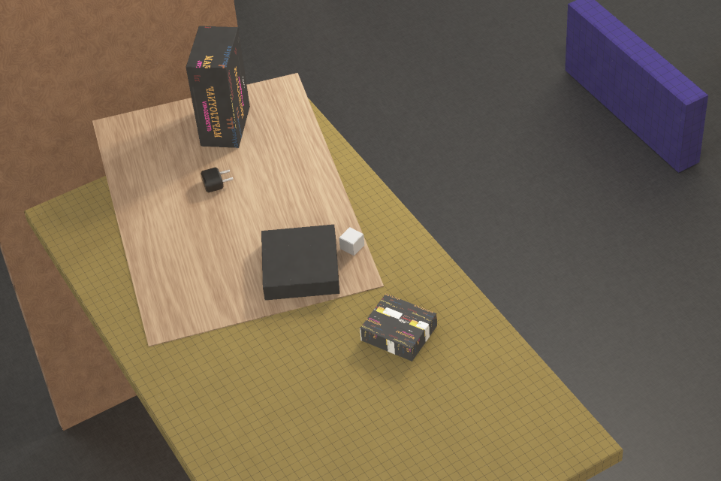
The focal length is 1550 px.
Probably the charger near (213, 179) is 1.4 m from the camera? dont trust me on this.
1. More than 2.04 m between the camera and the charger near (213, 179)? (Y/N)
Y
